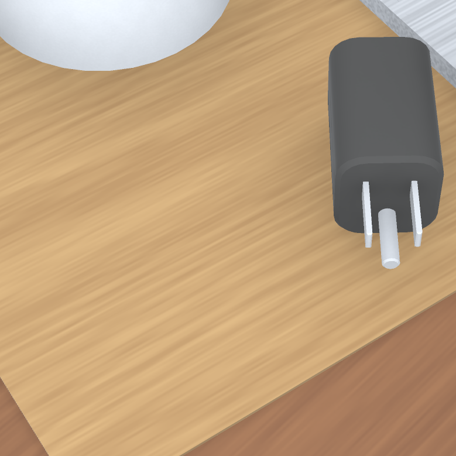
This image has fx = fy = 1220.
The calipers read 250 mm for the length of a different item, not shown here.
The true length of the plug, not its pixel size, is 65 mm.
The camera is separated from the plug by 316 mm.
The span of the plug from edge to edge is 29 mm.
